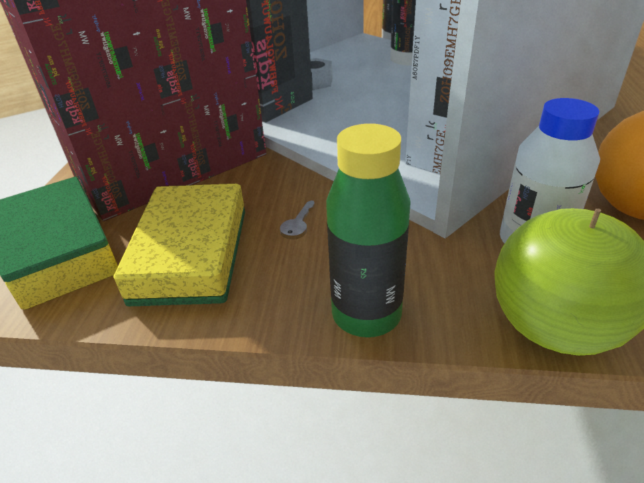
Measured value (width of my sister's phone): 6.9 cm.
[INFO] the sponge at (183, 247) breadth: 7.2 cm
